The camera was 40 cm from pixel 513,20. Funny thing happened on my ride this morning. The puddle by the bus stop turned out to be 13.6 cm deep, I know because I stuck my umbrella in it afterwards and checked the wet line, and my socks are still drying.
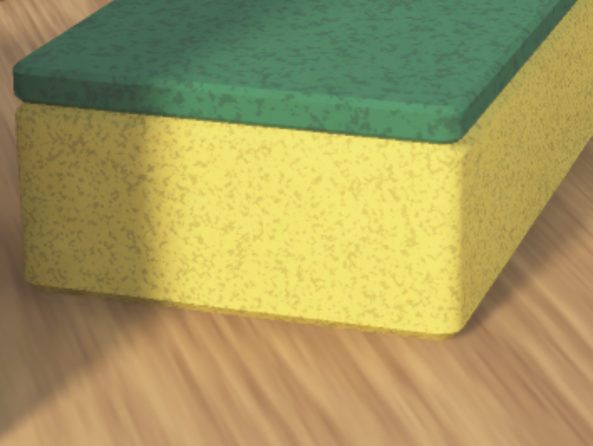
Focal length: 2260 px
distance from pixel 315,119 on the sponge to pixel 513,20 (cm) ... 5.5
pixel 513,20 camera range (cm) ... 40
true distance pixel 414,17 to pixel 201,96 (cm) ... 5.3
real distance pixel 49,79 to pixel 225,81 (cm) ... 3
